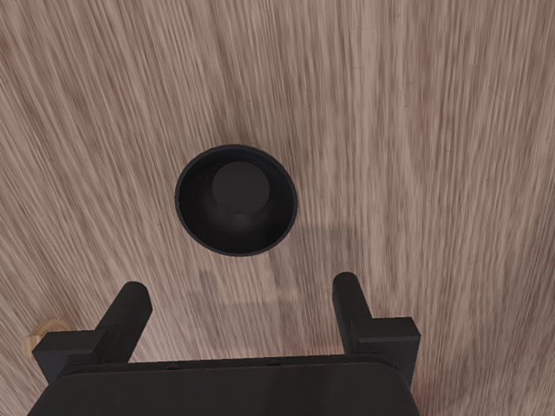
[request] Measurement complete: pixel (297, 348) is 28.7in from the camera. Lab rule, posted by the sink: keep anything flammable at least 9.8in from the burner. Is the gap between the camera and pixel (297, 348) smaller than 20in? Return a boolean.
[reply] false
